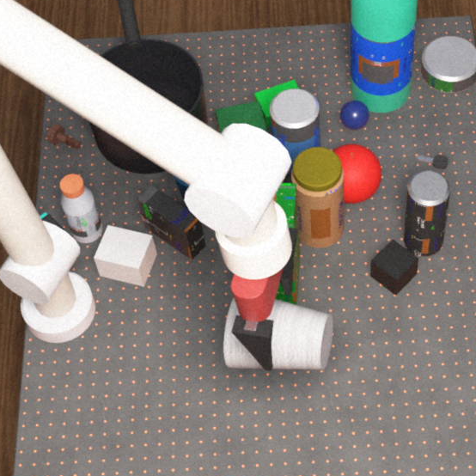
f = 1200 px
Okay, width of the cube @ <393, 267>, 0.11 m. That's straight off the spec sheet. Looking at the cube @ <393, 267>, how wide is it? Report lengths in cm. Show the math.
True size ≈ 11.0 cm (from the question)
No estimate is needed, so the answer is 11.0 cm.
